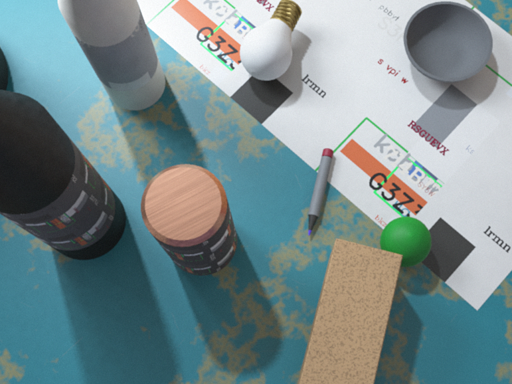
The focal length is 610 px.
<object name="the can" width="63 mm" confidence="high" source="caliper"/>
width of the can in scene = 63 mm.
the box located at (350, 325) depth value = 497 mm.
